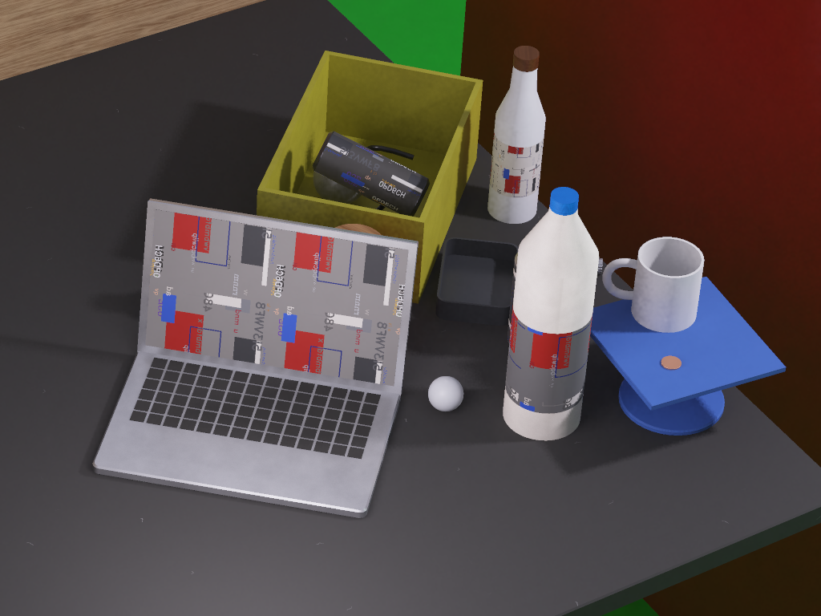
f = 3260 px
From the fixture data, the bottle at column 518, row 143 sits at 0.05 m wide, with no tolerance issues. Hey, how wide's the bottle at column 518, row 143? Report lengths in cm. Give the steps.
Physical span = 5.0 cm (from the question)
No estimate is needed, so the answer is 5.0 cm.
